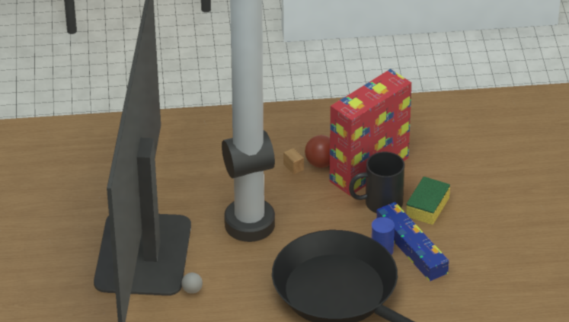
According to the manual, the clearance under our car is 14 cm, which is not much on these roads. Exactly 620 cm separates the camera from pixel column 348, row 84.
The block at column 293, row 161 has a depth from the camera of 467 cm.
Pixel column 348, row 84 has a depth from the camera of 620 cm.
